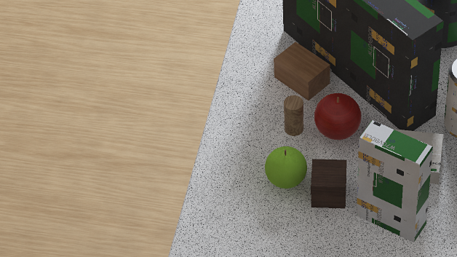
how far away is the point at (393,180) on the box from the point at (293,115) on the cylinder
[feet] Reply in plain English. It's about 0.8 feet.
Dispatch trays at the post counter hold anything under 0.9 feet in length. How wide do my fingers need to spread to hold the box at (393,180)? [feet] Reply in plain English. I'd say 0.3 feet.
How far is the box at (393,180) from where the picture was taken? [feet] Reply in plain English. 6.4 feet, roughly.
